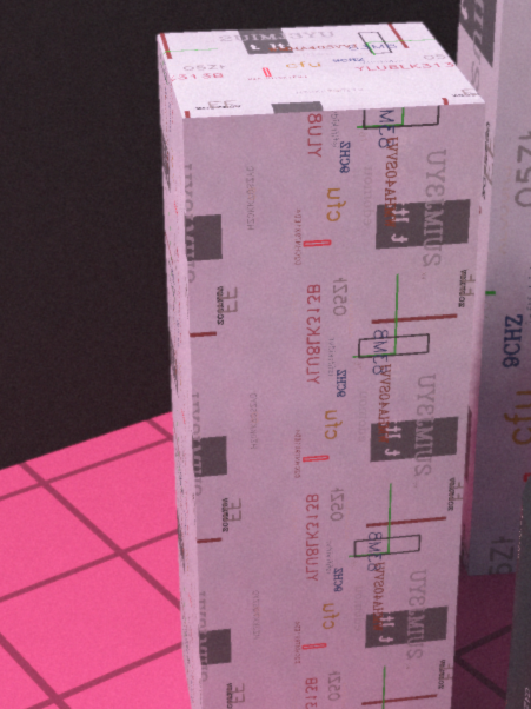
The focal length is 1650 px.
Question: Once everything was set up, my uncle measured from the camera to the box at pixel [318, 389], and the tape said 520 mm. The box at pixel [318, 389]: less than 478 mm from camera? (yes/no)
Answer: no

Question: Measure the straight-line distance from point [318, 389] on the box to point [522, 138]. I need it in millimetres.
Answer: 153 mm

